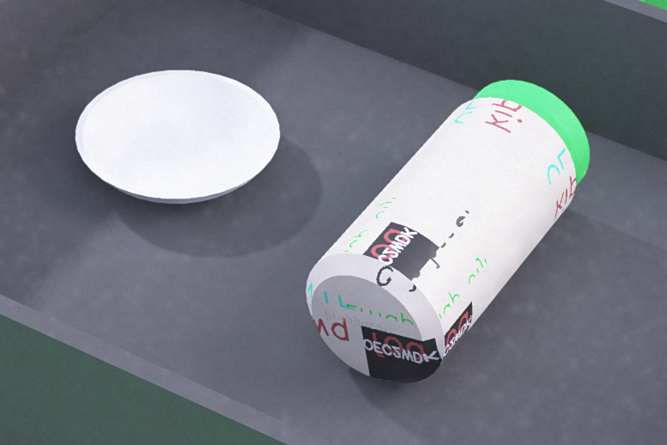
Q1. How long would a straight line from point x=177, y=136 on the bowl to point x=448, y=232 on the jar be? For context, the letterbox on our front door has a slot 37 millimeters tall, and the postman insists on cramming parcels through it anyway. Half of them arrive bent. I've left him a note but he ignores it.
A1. Roughly 175 millimeters in a straight line.

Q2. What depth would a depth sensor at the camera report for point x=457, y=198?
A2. Around 903 millimeters.

